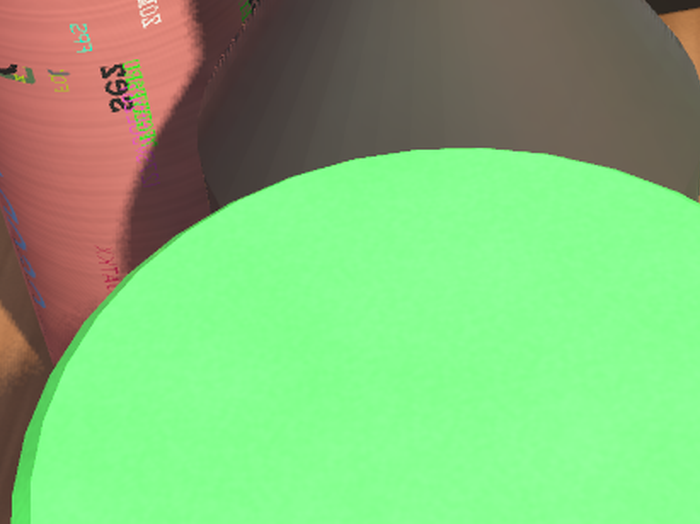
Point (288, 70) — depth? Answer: 0.189 meters.
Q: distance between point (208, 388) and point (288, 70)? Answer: 0.061 meters.
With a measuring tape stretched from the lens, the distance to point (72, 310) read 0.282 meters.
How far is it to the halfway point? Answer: 0.141 meters.
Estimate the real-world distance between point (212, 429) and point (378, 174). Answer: 0.031 meters.
